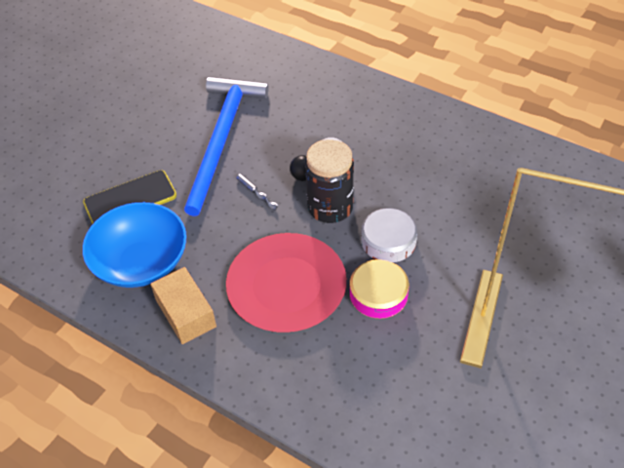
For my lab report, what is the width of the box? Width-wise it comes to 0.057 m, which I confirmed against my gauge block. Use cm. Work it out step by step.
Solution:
True size ≈ 5.7 cm (your figure)
There's nothing to calculate: the width is 5.7 cm.
